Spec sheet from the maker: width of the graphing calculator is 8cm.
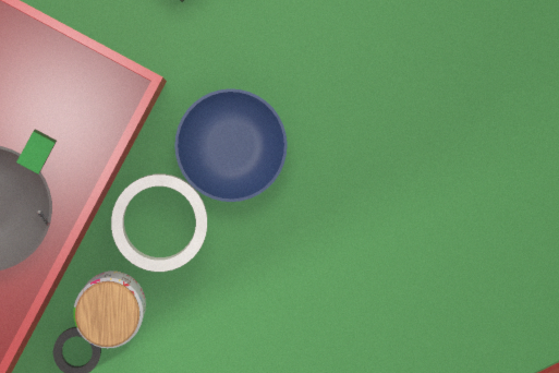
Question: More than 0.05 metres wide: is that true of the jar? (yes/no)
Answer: yes

